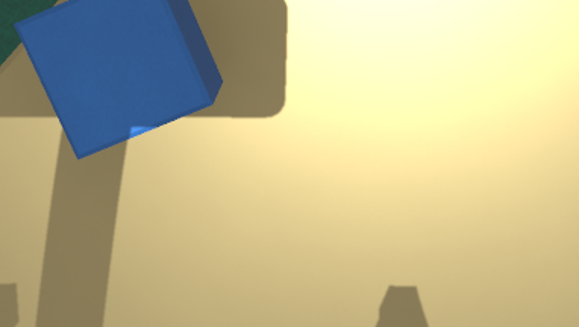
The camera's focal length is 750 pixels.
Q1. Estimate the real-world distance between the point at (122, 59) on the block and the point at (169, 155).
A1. 49 mm

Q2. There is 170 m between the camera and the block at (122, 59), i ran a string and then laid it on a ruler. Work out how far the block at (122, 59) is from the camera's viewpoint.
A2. I think there's been a mix-up: it looks like 173 mm, not 170 m.

